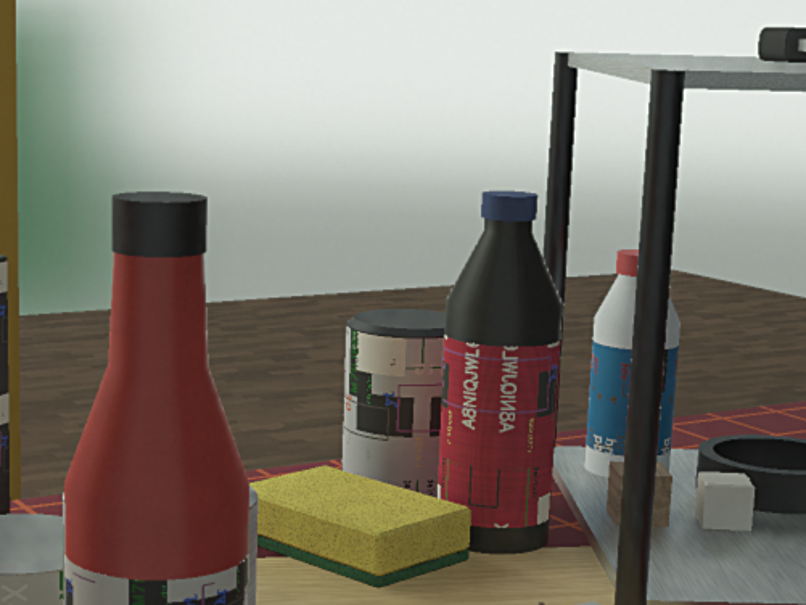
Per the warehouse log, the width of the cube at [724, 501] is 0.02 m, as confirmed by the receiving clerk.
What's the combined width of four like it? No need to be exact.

0.08 m

